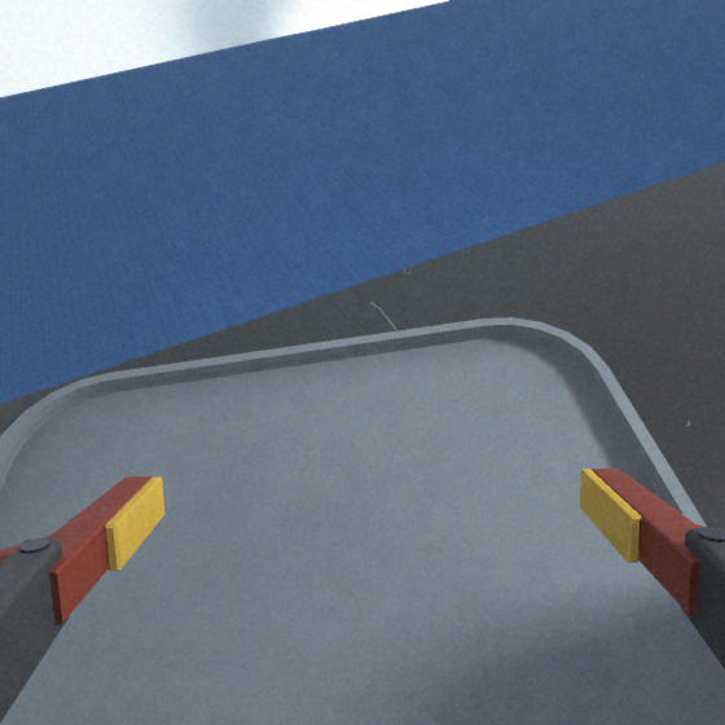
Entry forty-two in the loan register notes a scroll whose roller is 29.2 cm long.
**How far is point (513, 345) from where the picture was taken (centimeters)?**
30.7 centimetres

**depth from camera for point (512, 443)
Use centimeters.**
26.2 centimetres

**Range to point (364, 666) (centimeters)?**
20 centimetres

